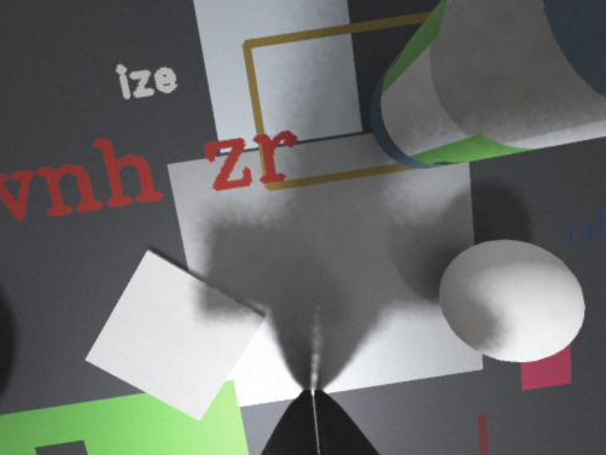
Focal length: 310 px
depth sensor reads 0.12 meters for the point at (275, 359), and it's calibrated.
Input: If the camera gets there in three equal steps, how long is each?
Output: 0.04 meters.
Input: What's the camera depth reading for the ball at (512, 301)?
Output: Around 0.085 meters.
